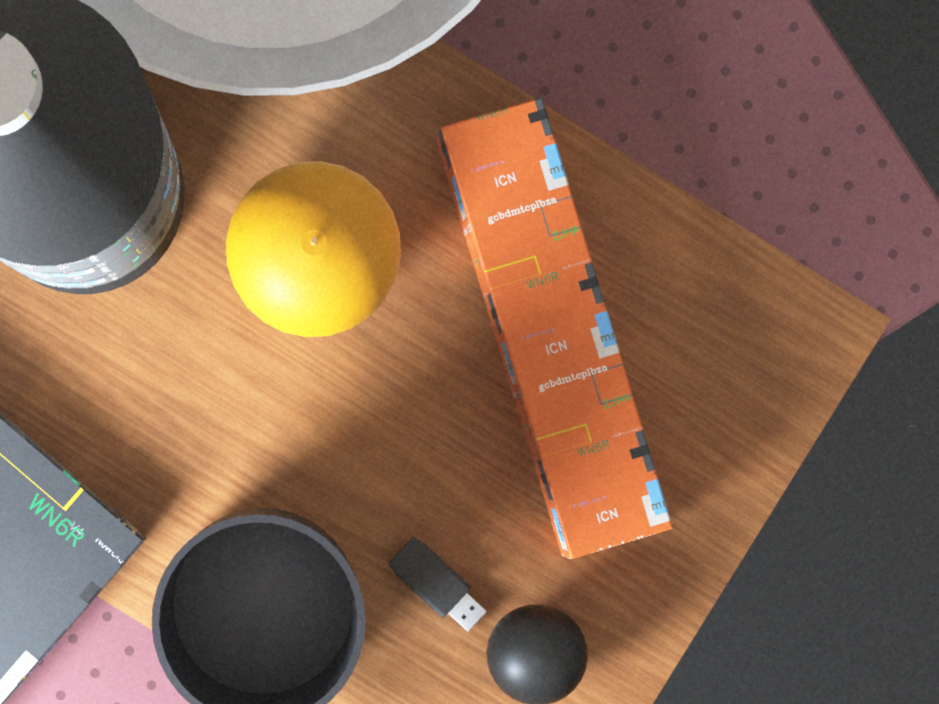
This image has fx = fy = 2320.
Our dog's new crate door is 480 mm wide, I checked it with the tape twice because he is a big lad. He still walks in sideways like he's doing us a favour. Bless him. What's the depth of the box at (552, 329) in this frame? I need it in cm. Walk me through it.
Physical span ≈ 4.7 cm
Endpoints: (499, 345), (607, 312)
Span in pixels = √((607 - 499)² + (345 - 312)²) = 113 px
Depth = focal length · physical span / span in pixels = 2320 · 4.7 / 113 = 96.5 cm
